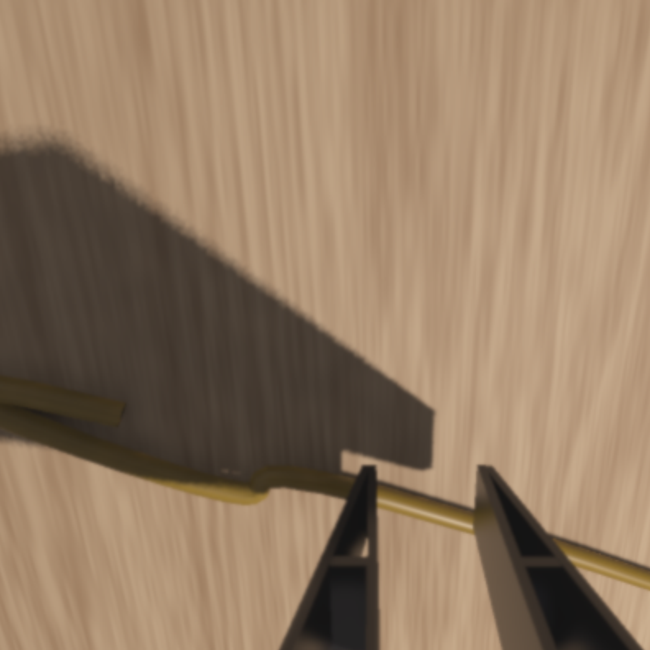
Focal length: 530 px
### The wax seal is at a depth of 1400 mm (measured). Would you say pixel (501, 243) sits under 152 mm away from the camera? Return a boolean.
True

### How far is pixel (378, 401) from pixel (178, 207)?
63 mm

